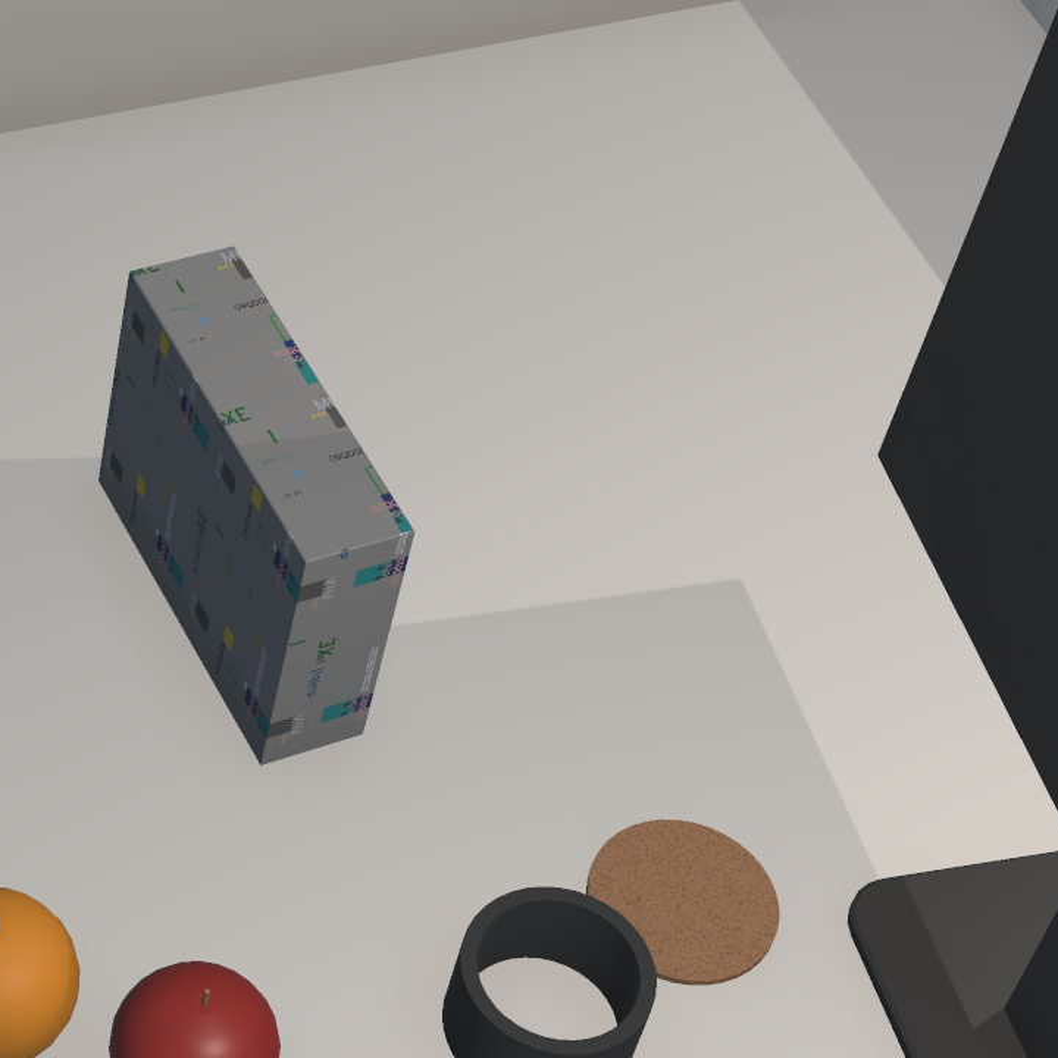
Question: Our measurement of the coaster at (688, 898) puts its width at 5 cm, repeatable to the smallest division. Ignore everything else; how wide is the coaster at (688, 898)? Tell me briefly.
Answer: 5 cm wide.

